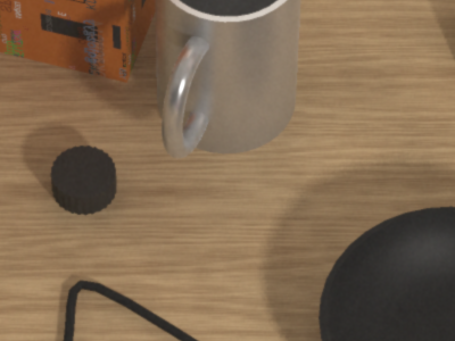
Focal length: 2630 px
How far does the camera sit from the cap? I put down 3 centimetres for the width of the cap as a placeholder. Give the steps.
True size: about 3.0 cm
Edges: (51, 180), (115, 180)
Apparent size = 115 - 51 = 64 px
Depth = focal length * true size / apparent size = 2630 * 3.0 / 64 = 123.3 cm
